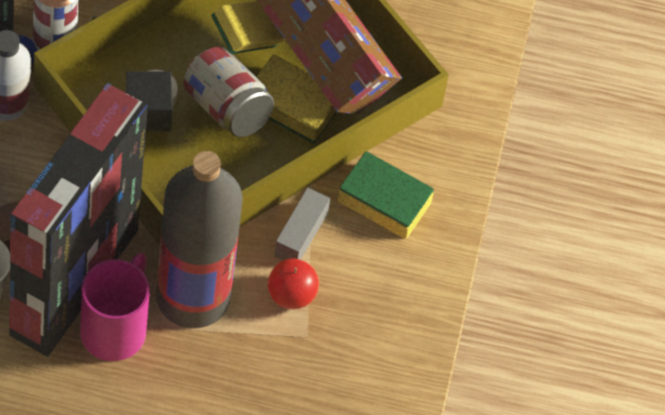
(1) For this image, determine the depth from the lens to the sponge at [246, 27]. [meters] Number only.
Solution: 4.39
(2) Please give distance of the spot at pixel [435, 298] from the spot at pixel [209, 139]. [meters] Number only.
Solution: 0.34
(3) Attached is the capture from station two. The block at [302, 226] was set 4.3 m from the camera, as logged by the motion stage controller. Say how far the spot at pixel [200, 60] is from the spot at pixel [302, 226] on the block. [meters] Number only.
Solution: 0.24
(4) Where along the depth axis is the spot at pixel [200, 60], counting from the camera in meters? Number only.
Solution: 4.35
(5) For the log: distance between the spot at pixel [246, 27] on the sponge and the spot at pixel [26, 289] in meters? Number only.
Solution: 0.47
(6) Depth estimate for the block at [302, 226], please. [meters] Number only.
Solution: 4.3
